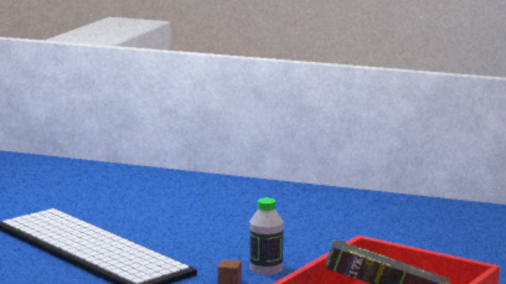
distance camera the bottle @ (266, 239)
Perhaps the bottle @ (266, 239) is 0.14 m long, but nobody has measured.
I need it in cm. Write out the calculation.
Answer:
Physical span ≈ 13.2 cm
Endpoints: (266, 199), (266, 274)
Span in pixels = 274 − 199 = 75 px
Focal length ≈ 1240 px
Distance = focal length × physical span / span in pixels = 1240 × 13.2 / 75 = 218.2 cm
